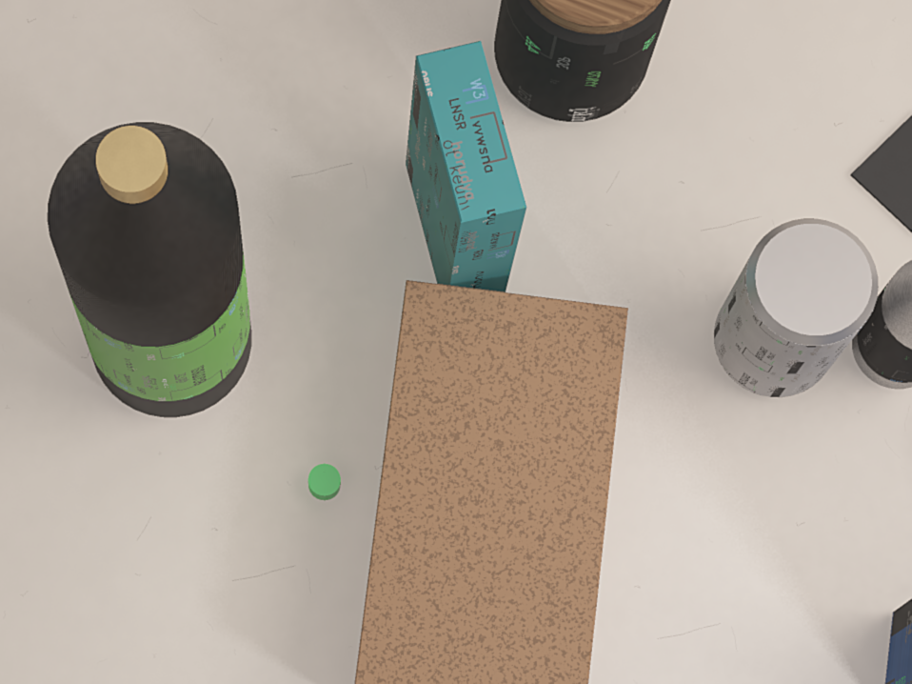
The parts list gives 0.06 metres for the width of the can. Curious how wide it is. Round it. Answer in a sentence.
The width across the can works out to 0.06 metres.
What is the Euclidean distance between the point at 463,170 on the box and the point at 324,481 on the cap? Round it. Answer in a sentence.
Going straight from the point at 463,170 on the box to the point at 324,481 on the cap covers 0.2 metres.
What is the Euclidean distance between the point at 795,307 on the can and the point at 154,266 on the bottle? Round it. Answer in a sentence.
The straight-line distance between the point at 795,307 on the can and the point at 154,266 on the bottle is 0.32 metres.
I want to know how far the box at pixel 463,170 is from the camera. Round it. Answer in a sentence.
The box at pixel 463,170 has a depth from the camera of 1.23 metres.
